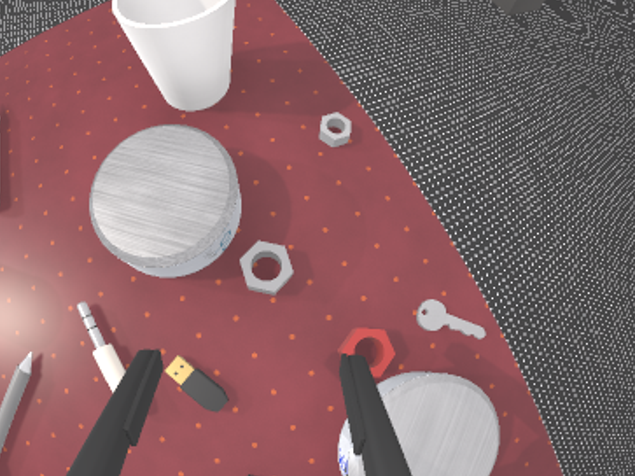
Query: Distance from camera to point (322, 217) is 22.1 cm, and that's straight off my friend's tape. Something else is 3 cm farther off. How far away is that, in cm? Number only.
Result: 25.1
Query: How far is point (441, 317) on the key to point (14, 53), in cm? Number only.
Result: 42.4
